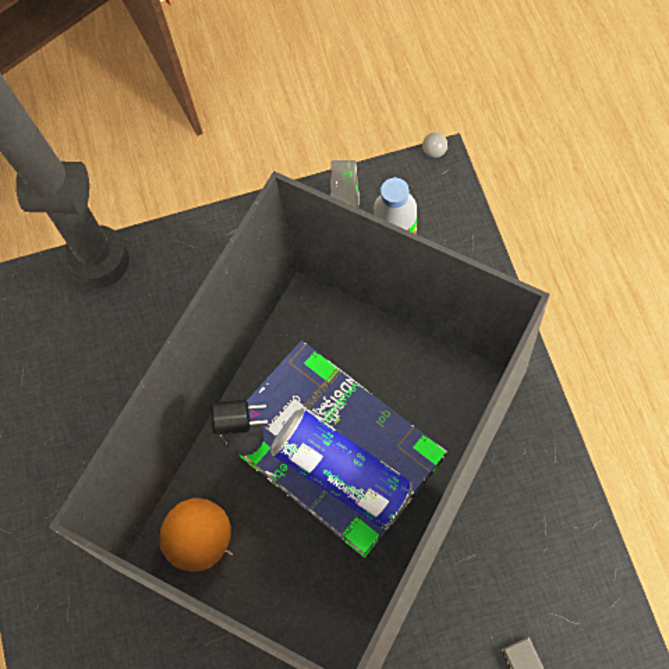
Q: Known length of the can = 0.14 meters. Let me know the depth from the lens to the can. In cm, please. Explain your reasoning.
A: True size ≈ 14.0 cm (your figure)
Opposite edges: (282, 428), (403, 509)
Size in the image = √((403 − 282)² + (509 − 428)²) = 146 px
Focal length ≈ 1040 px
Distance from the camera = focal length × true size / size in the image = 1040 × 14.0 / 146 = 99.7 cm
